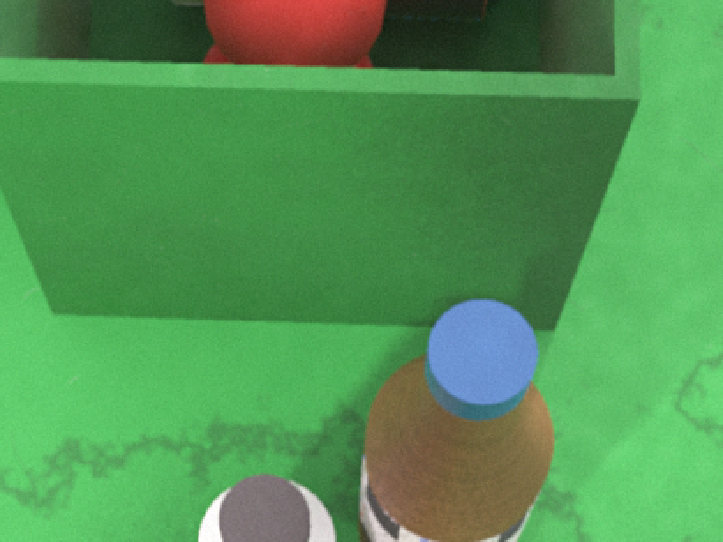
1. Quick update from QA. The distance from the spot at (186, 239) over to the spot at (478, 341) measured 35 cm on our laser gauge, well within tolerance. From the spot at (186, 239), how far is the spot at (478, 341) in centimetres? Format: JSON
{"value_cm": 35}
